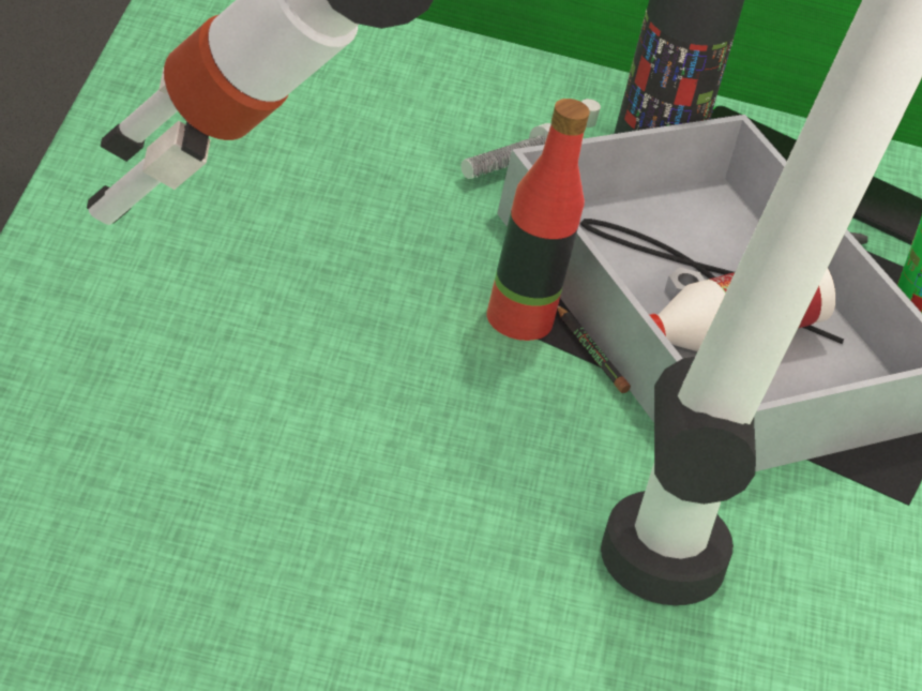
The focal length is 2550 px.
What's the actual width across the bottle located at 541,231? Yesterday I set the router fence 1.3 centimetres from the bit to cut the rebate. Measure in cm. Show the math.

Depth ≈ 219.1 cm
Opposite edges: (511, 210), (577, 227)
Apparent size = √((577 - 511)² + (227 - 210)²) = 68 px
Actual size = depth × apparent size / focal length = 219.1 × 68 / 2550 = 5.8 cm
